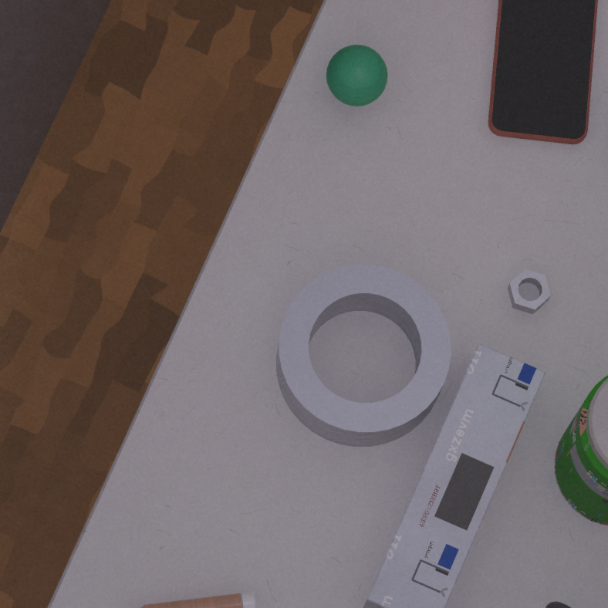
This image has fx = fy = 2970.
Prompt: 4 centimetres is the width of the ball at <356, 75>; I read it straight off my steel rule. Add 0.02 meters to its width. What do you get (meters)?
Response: 0.06 meters

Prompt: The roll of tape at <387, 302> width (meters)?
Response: 0.11 meters

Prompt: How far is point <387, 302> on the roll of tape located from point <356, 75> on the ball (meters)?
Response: 0.15 meters

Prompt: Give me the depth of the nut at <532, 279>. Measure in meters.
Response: 1.95 meters

